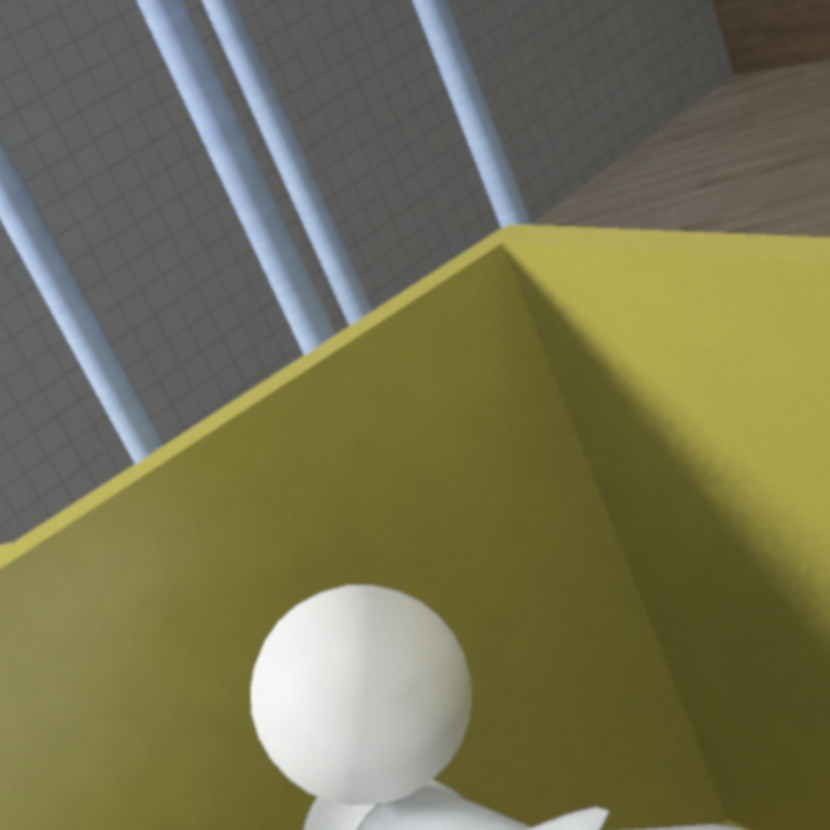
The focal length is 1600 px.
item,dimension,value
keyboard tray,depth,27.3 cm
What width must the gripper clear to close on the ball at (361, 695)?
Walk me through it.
Distance from the camera ≈ 28.1 cm
Edge pixels: (252, 695), (470, 695)
Size in pixels = 470 - 252 = 218 px
True size = distance from the camera * size in pixels / focal length = 28.1 * 218 / 1600 = 3.8 cm
